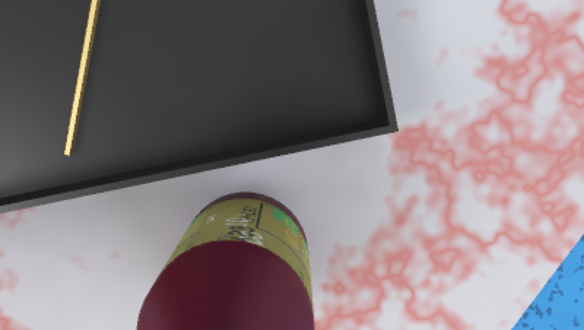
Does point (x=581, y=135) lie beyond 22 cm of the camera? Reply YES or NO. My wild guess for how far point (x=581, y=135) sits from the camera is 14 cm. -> YES
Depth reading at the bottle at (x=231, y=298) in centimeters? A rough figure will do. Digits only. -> 20
